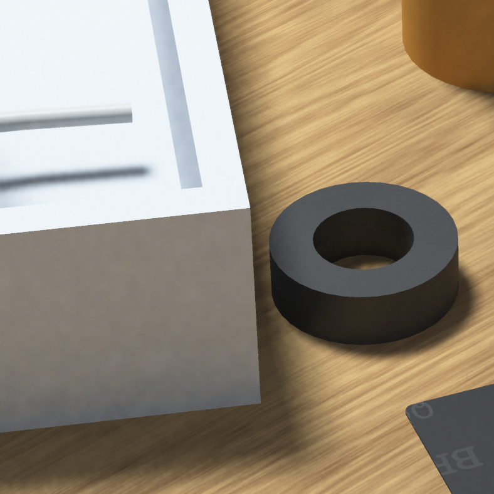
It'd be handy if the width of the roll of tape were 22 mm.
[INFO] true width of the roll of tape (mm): 59
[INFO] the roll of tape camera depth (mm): 1165
